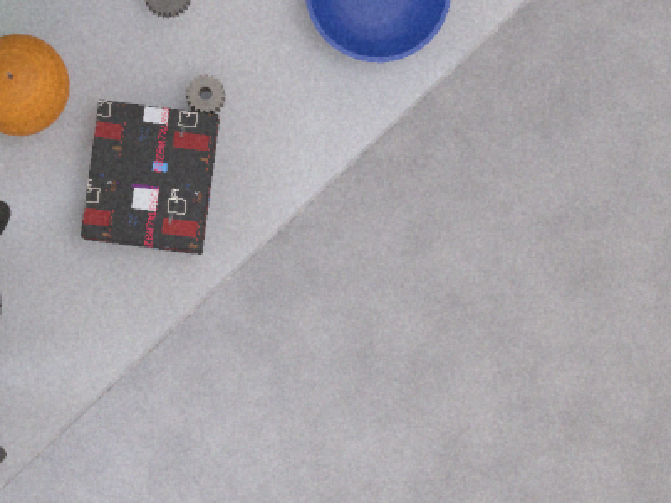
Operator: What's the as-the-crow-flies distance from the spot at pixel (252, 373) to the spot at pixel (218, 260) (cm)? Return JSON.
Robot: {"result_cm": 74}
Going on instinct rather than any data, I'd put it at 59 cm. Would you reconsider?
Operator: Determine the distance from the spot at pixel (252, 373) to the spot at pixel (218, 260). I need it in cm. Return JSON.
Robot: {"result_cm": 74}
